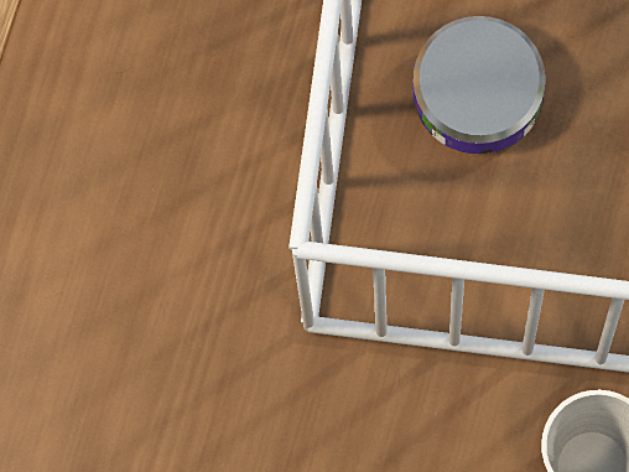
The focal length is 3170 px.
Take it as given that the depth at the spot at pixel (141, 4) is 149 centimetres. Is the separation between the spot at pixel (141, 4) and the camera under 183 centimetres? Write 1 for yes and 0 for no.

1

